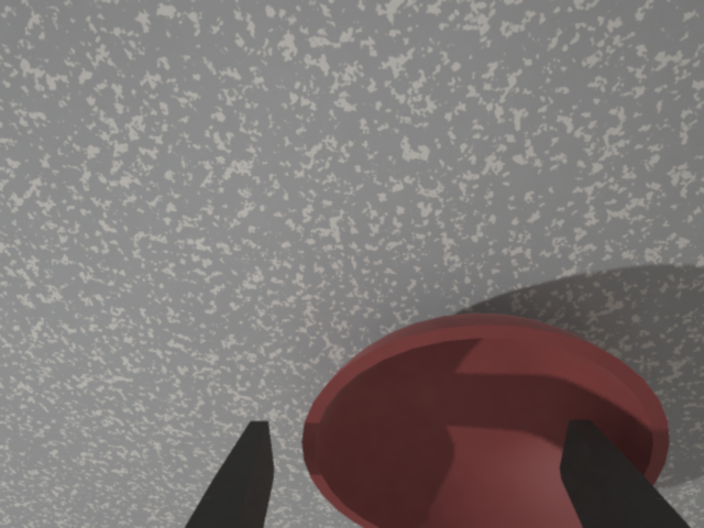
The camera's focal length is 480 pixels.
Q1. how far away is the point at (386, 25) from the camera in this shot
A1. approximately 82 mm

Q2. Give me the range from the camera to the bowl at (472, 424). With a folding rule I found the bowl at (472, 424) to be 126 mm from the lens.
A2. 126 mm

